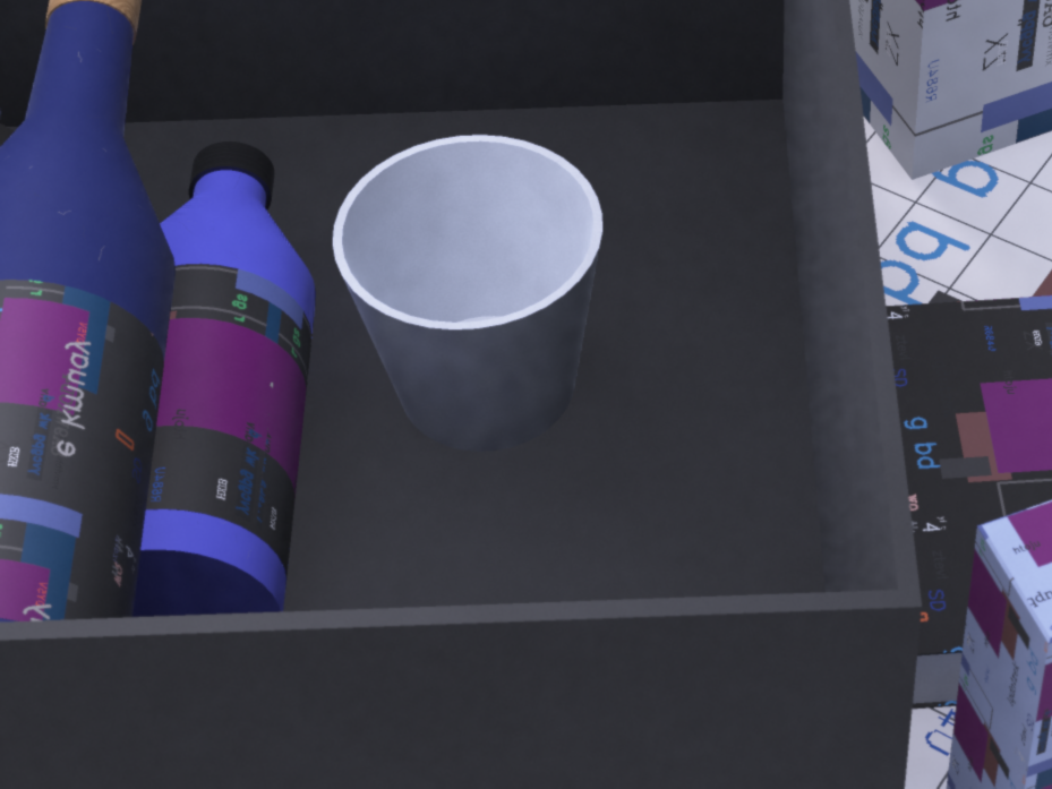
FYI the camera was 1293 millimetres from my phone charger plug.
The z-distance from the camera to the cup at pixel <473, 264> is 837 millimetres.
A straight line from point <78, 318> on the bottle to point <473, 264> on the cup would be 189 millimetres long.
